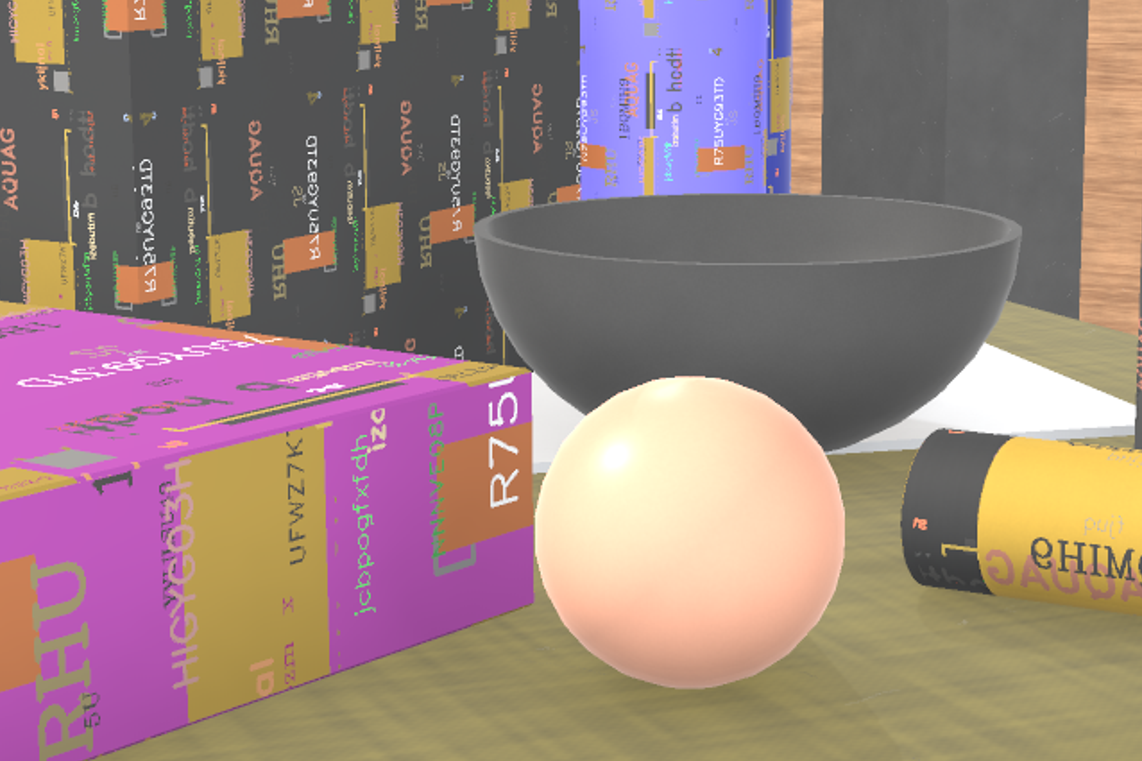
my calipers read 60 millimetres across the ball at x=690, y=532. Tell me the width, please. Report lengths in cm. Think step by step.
Real size: about 6.0 cm, as given
No estimate is needed, so the answer is 6.0 cm.
